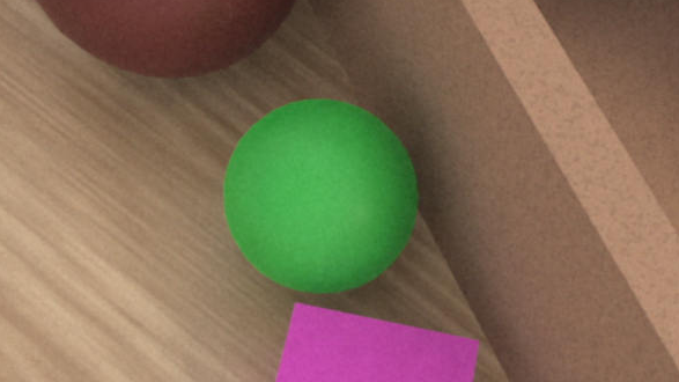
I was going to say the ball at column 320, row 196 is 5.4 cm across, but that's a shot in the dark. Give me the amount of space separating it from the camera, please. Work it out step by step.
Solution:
Physical size ≈ 4.1 cm
Edges: (251, 127), (389, 265)
Apparent size = √((389 - 251)² + (265 - 127)²) = 195 px
Focal length ≈ 1080 px
Depth = focal length · physical size / apparent size = 1080 · 4.1 / 195 = 22.7 cm
